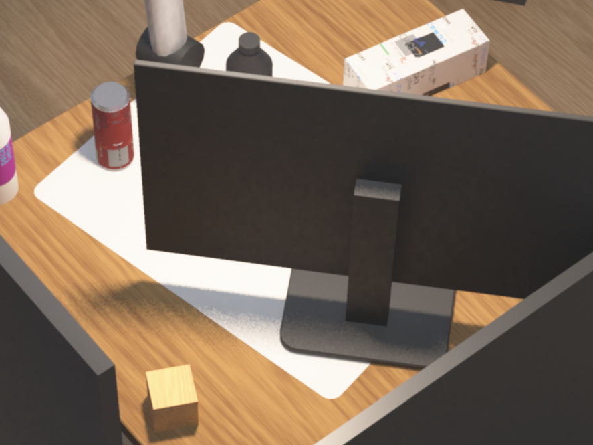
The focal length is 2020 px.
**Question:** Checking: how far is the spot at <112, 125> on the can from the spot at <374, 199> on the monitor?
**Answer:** 0.46 metres

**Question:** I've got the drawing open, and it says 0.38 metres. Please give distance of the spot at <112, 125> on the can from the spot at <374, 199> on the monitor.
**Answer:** 0.38 metres

